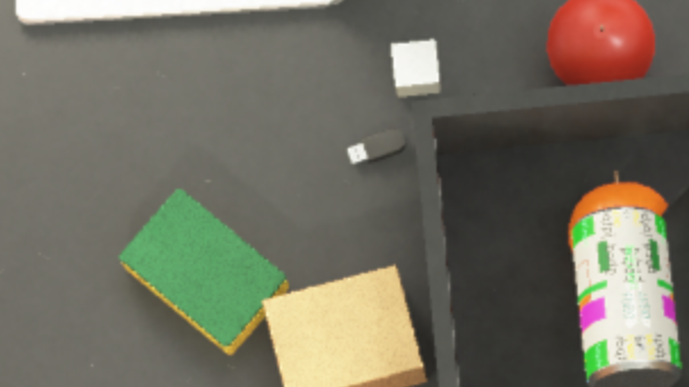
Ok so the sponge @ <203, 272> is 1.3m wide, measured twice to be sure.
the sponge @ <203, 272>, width About 0.07m, going by the photo. Is 1.3m a typo?
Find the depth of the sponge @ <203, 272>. 2.68m.
